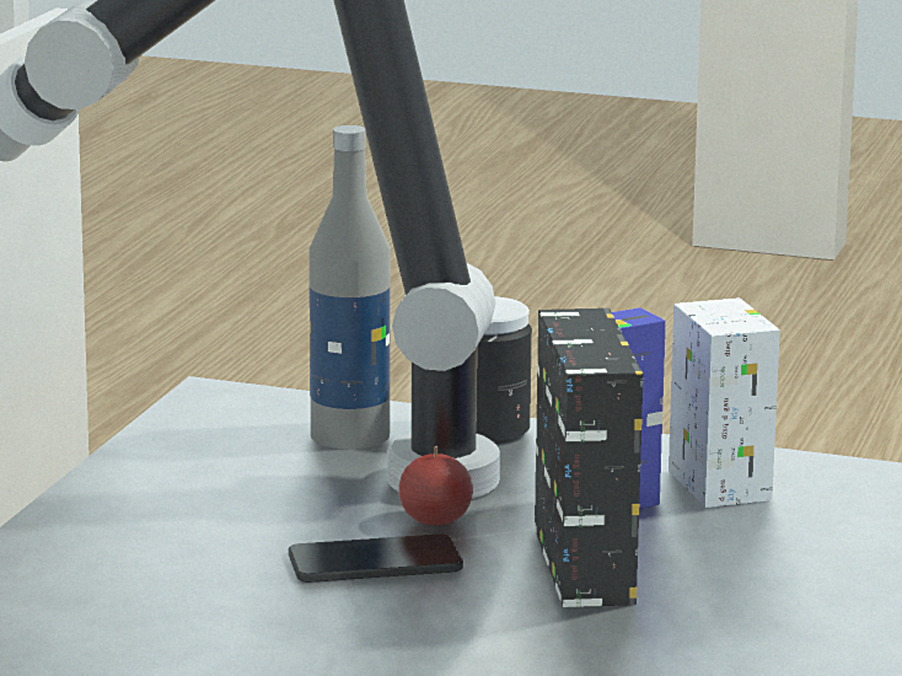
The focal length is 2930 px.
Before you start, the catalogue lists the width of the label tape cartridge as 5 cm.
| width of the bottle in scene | 7 cm |
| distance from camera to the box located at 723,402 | 260 cm |
